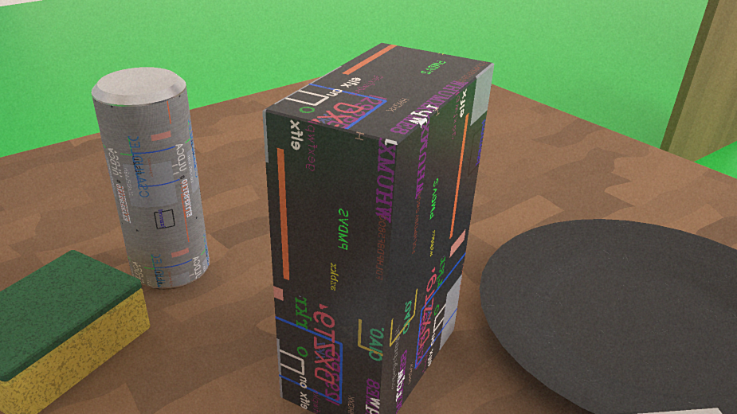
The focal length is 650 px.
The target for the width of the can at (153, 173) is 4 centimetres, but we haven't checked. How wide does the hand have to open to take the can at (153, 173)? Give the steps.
Depth ≈ 39.5 cm
Edge pixels: (113, 187), (197, 168)
Size in the image = √((197 - 113)² + (187 - 168)²) = 86 px
True size = depth × size in the image / focal length = 39.5 × 86 / 650 = 5.2 cm
